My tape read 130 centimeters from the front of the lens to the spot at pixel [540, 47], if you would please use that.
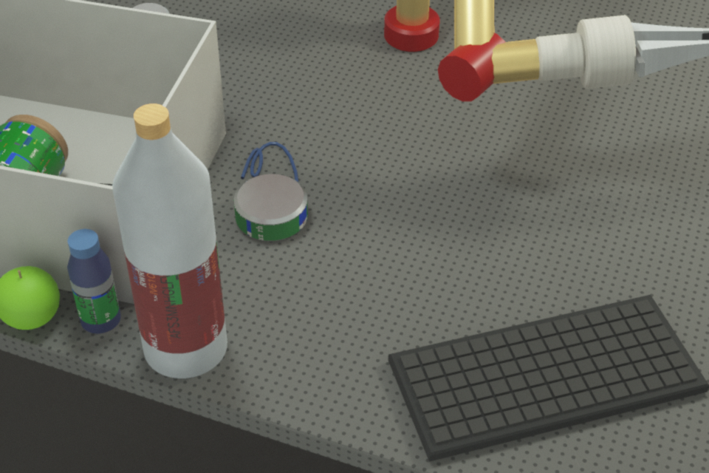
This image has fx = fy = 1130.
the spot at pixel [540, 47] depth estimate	130 centimeters
